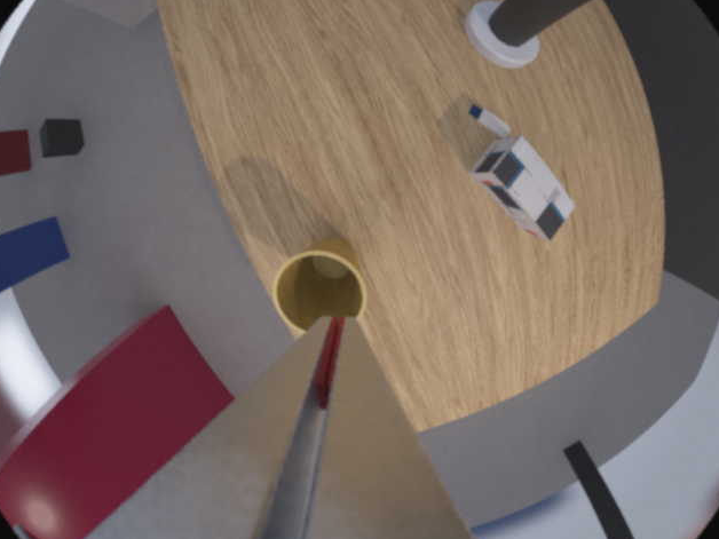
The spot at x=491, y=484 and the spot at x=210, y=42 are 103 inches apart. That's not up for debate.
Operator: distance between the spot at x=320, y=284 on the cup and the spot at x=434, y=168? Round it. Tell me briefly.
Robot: Straight line: 6 inches.
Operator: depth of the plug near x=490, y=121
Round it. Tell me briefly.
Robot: The camera is 7 inches from the plug near x=490, y=121.
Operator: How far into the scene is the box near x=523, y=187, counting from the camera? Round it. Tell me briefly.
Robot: 7 inches from the camera.
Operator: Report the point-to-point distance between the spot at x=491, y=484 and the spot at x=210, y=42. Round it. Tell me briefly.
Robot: The answer is 103 inches.
